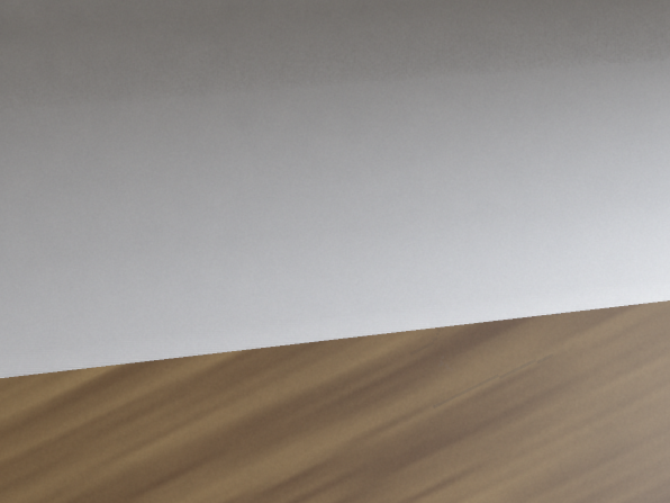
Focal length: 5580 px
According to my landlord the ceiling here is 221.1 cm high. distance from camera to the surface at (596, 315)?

102.6 cm

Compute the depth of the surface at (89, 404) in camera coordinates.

102.6 cm

